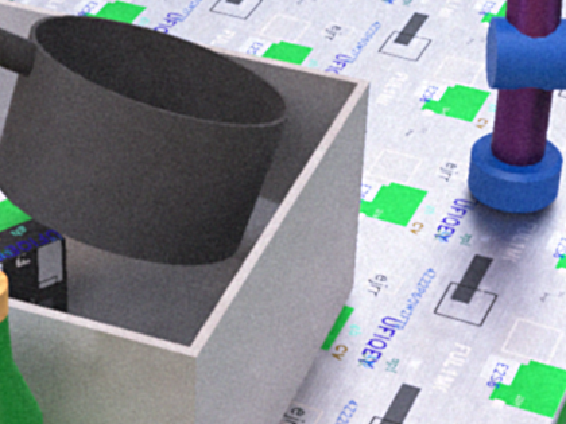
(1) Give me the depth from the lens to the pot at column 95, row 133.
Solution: 111.9 cm or so.
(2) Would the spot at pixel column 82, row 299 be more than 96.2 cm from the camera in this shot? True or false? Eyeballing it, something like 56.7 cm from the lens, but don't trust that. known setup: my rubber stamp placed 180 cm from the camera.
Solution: true
